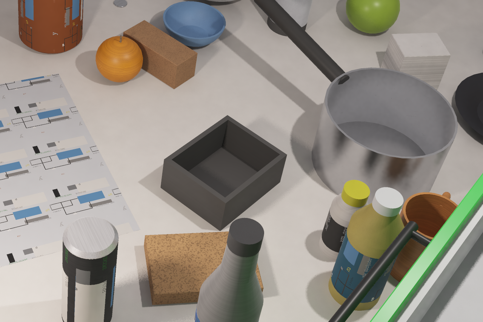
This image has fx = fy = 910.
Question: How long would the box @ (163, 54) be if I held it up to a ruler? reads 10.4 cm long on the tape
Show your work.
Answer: Real size ~ 10.4 cm, as given
So the length is 10.4 cm.
